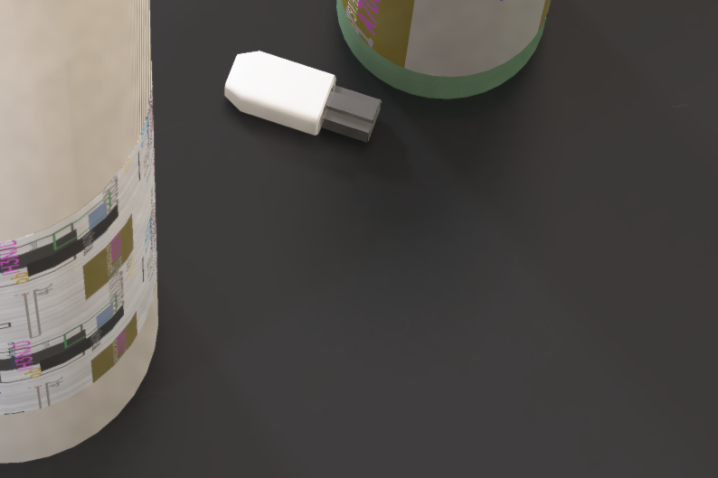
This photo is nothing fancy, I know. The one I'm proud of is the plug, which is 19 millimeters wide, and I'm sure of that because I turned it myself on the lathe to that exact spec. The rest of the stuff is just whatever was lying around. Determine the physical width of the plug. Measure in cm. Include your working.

True size = 1.9 cm (given)
So the width is 1.9 cm.
